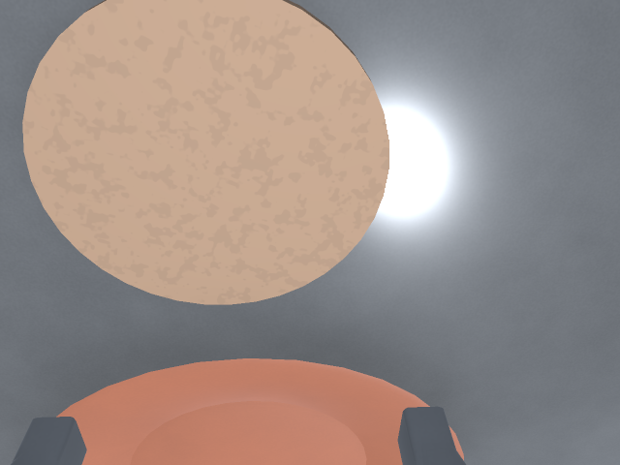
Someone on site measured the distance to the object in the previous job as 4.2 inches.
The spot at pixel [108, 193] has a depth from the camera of 5.4 inches.
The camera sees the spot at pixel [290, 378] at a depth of 6.8 inches.
